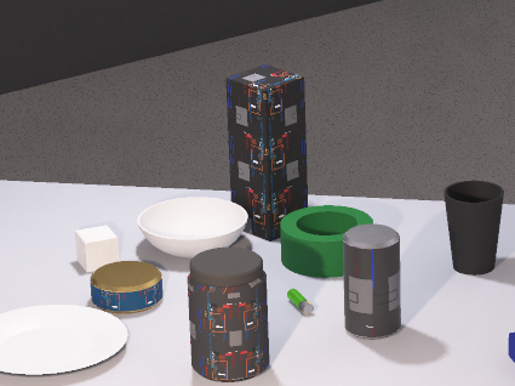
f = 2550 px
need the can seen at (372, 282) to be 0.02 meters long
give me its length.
About 0.13 meters.
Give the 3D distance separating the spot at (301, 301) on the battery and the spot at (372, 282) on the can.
About 0.14 meters.
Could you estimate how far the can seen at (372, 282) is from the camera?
About 2.94 meters.
